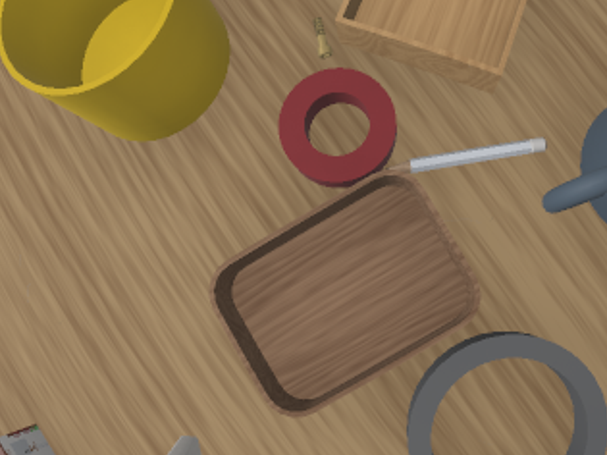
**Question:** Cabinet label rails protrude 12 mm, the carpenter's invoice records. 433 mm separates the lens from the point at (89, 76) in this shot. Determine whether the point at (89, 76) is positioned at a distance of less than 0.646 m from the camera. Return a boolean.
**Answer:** True

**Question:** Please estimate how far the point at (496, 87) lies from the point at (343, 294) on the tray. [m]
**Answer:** 0.17 m

